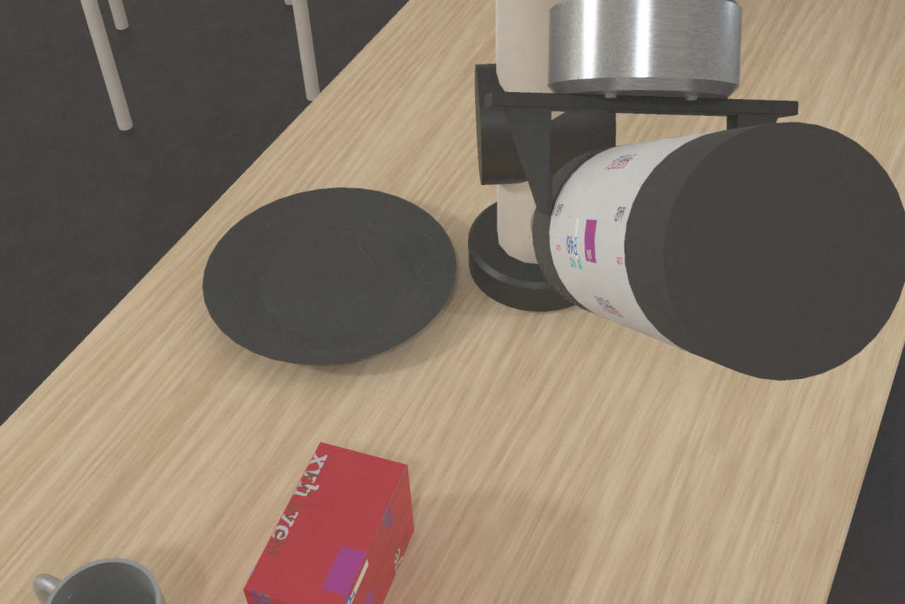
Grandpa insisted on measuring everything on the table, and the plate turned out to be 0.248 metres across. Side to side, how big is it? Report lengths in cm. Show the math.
Physical span = 24.8 cm (from the question)
No estimate is needed, so the answer is 24.8 cm.
